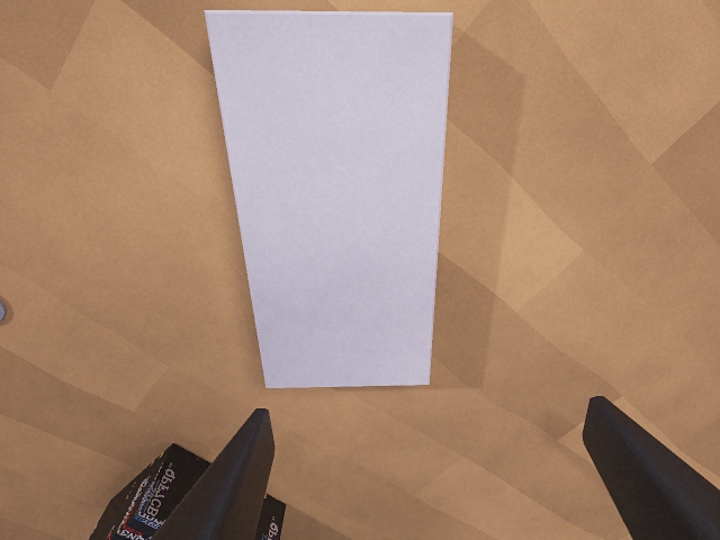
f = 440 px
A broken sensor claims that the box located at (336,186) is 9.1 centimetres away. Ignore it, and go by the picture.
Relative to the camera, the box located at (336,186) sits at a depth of 14.4 centimetres.
